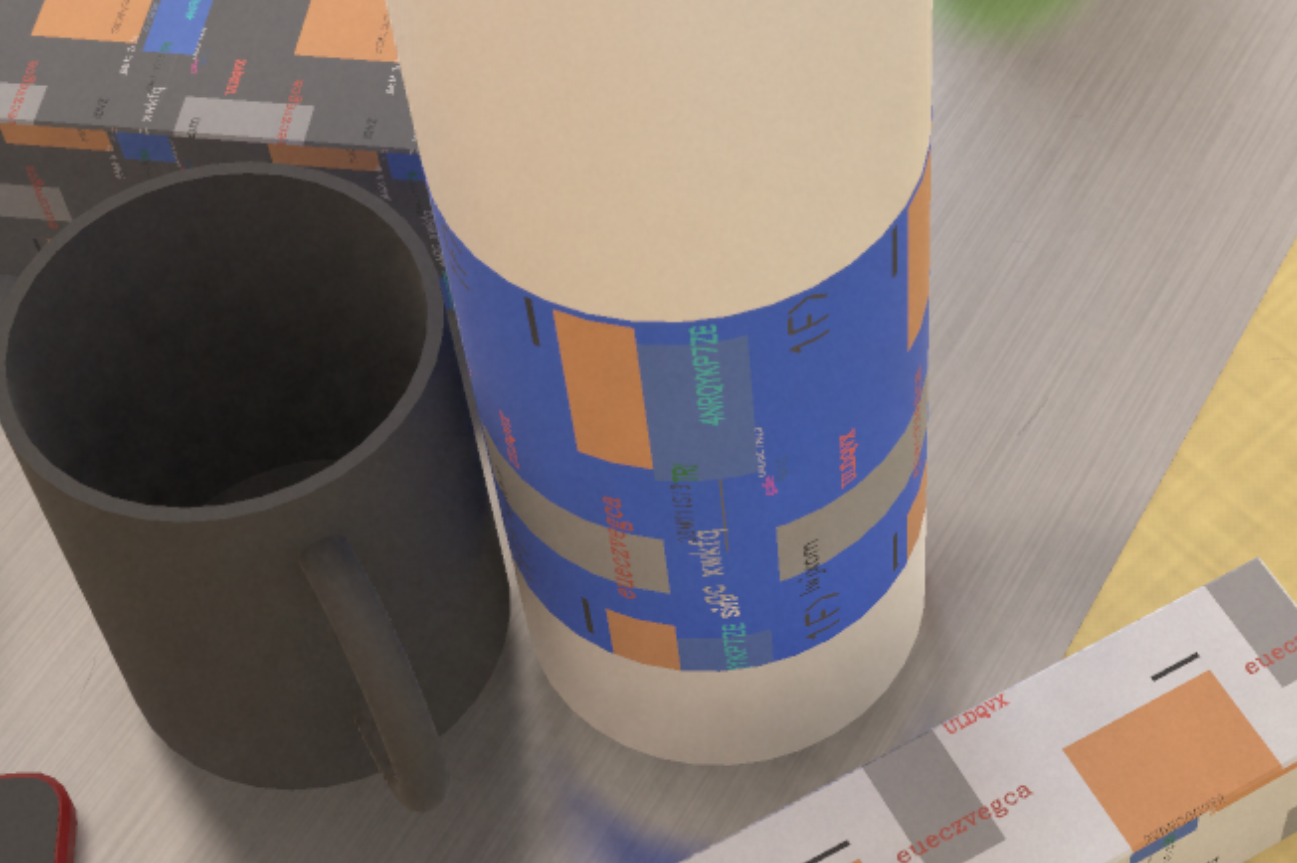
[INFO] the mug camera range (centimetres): 56.9
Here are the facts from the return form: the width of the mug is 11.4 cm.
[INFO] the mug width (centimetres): 11.4
